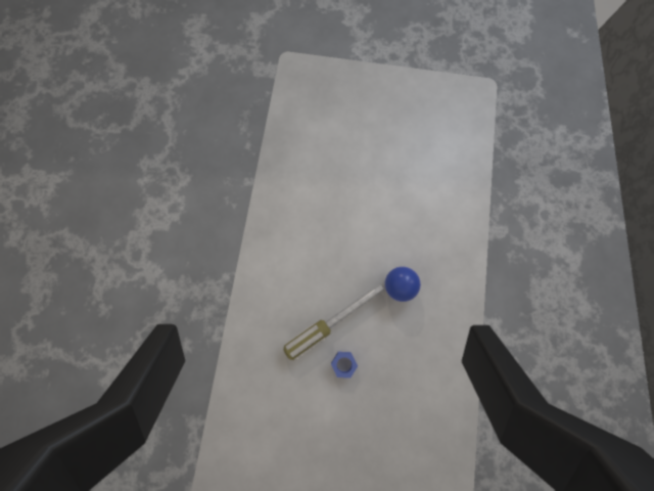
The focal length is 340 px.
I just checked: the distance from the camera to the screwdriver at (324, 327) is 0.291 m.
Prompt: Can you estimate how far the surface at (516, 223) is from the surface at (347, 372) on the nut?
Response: Straight line: 0.216 m.

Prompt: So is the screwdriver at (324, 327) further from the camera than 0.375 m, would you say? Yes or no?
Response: No.

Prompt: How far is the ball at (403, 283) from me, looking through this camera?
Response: 0.283 m.

